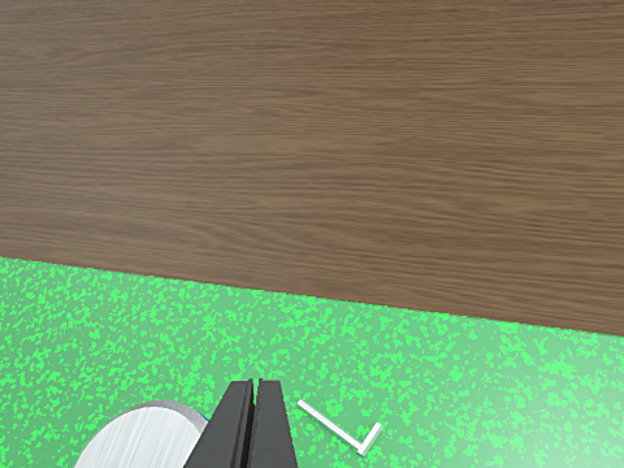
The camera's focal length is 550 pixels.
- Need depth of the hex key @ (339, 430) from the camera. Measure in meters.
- about 0.314 m
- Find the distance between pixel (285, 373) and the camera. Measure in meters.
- about 0.347 m
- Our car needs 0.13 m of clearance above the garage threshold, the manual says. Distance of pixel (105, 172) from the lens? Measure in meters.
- about 1.669 m
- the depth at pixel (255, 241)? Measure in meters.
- about 1.387 m
